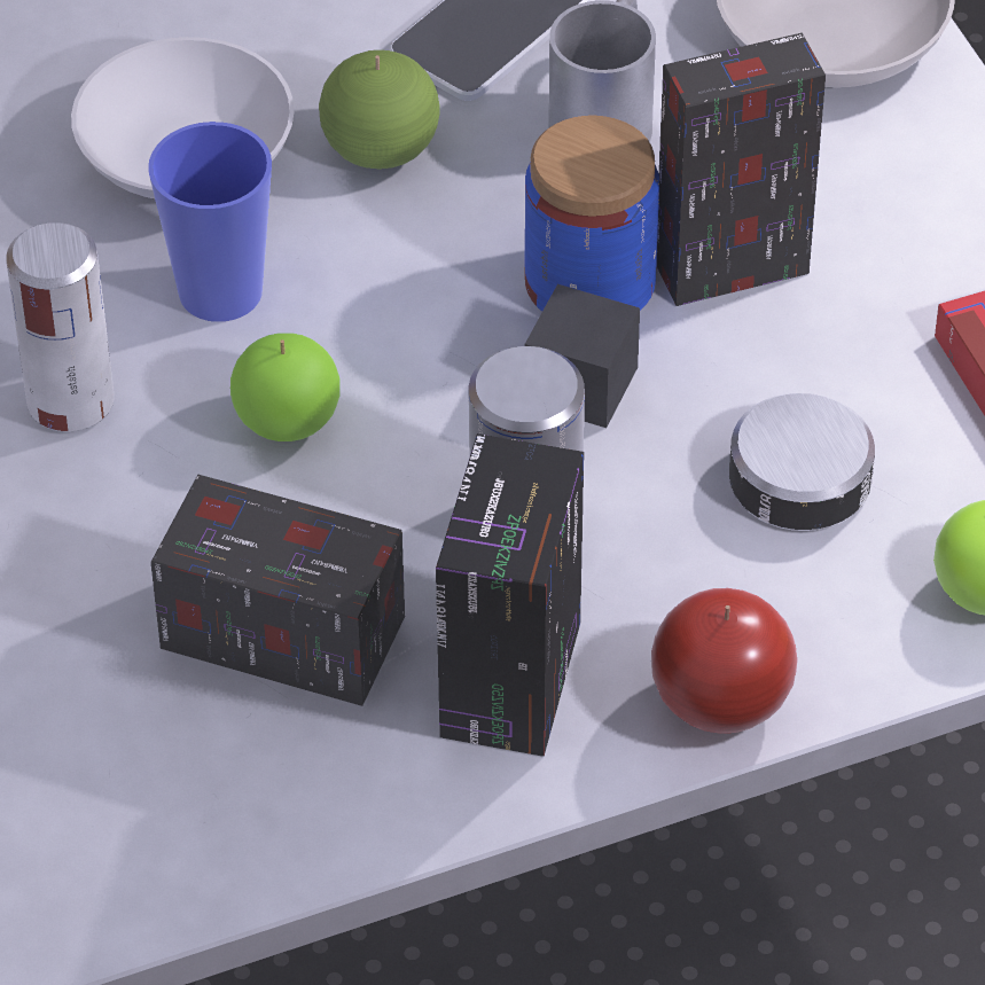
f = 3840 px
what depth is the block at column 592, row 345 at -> 2.29 meters
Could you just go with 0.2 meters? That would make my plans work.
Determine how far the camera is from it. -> 2.29 meters
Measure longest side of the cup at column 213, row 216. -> 0.12 meters
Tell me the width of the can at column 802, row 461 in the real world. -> 0.08 meters
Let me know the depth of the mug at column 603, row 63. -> 2.49 meters
